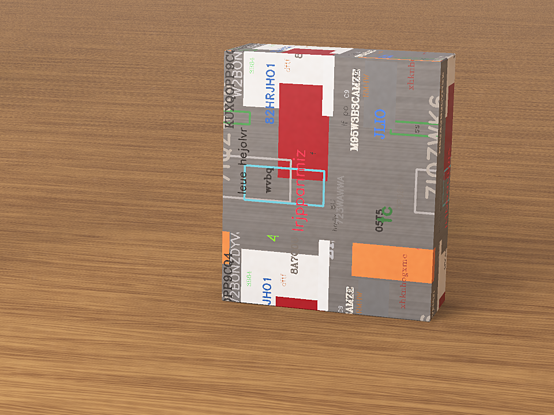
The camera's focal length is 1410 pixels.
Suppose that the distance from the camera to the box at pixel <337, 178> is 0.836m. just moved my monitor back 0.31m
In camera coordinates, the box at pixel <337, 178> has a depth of 0.836m.
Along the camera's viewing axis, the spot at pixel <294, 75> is 0.831m out.
